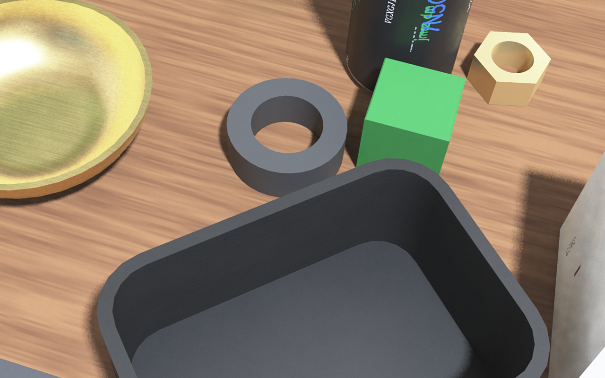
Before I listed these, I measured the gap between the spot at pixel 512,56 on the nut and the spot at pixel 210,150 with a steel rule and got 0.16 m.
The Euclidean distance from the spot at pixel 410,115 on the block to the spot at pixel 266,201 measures 0.075 m.
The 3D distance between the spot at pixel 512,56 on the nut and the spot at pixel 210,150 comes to 0.16 m.
